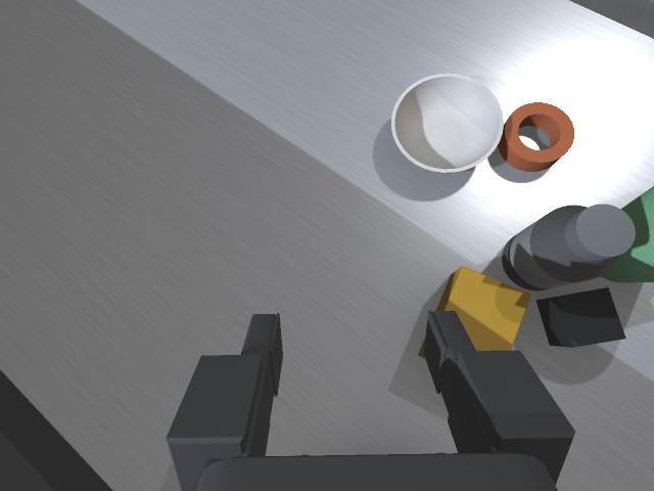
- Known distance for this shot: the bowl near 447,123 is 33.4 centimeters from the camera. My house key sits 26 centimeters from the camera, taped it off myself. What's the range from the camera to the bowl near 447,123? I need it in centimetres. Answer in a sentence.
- The range from the camera to the bowl near 447,123 is 33.4 centimeters.
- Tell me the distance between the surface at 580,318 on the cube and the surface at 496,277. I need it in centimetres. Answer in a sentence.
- Between the surface at 580,318 on the cube and the surface at 496,277, the distance is 6.4 centimeters.
